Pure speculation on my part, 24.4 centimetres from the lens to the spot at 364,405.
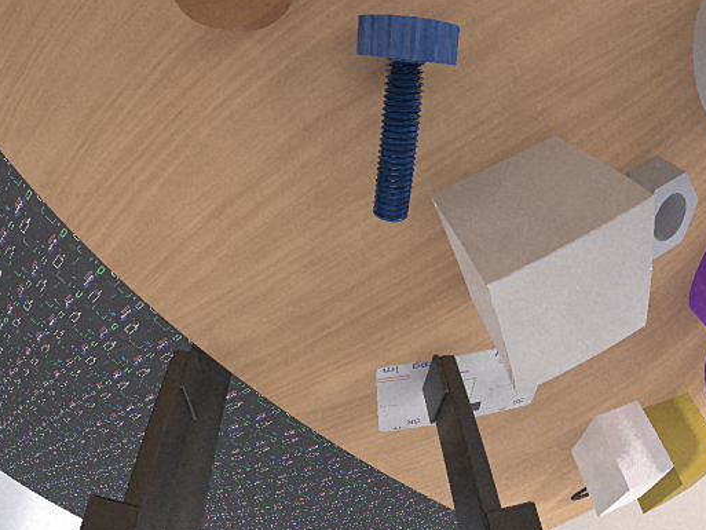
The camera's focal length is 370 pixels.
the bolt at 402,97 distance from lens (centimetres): 8.1
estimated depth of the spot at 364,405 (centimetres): 17
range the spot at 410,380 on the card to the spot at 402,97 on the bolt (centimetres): 12.1
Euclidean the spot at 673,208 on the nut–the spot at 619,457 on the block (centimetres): 17.1
